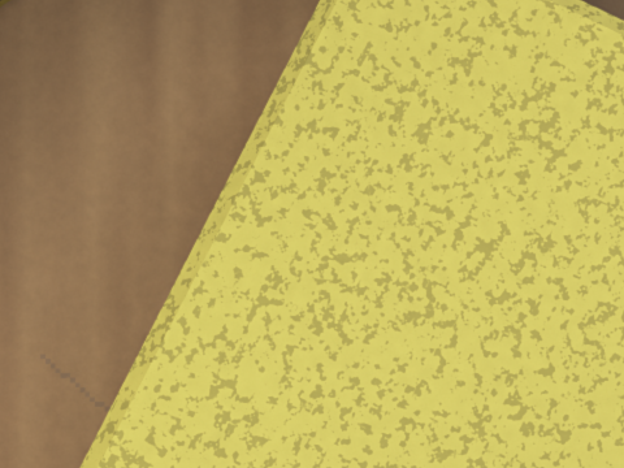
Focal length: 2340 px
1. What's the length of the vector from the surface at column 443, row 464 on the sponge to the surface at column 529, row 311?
It comes to 18 mm.
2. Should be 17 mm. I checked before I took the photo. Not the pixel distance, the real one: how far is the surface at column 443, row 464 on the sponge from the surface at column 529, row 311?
The stated value is 17 mm.
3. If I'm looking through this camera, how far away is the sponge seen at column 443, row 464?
Depth: 223 mm.
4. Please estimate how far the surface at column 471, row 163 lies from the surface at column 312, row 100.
17 mm
